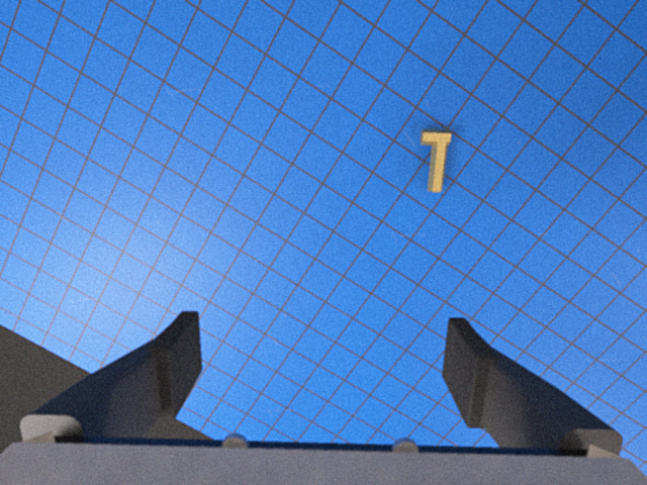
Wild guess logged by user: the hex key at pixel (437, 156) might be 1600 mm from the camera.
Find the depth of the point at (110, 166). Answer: about 242 mm
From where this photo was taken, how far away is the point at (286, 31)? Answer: about 215 mm
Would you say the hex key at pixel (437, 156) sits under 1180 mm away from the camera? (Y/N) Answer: Y
